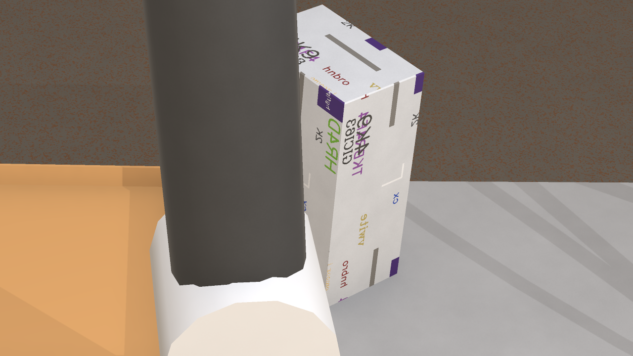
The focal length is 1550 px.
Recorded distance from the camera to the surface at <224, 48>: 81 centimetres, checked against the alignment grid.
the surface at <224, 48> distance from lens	81 centimetres
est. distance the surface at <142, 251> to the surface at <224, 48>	47.2 centimetres
